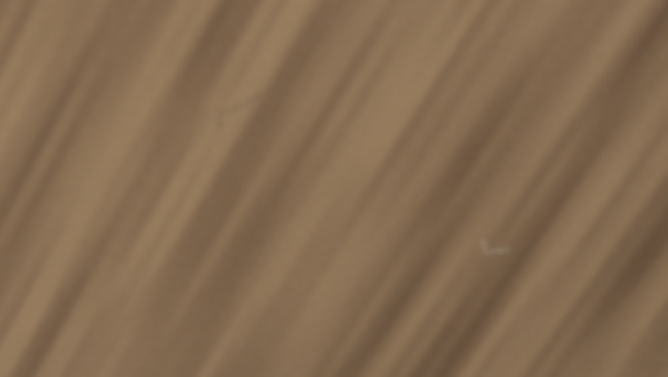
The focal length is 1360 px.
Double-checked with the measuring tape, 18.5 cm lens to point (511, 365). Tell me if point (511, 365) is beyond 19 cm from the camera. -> Nope.
